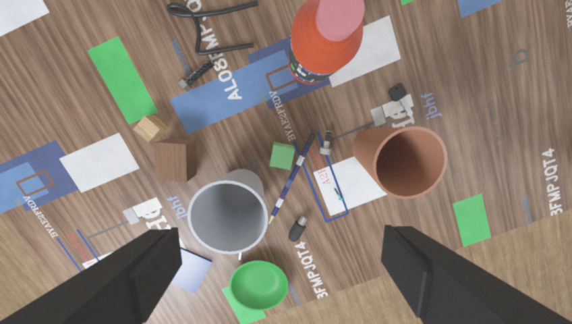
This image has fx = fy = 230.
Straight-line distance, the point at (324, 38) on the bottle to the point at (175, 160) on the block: 225 millimeters.
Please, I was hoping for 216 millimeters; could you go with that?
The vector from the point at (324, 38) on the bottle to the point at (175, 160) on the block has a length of 225 millimeters.
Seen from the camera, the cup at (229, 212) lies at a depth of 316 millimeters.
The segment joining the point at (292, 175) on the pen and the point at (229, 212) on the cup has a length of 101 millimeters.
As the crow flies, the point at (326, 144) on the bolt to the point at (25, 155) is 421 millimeters.
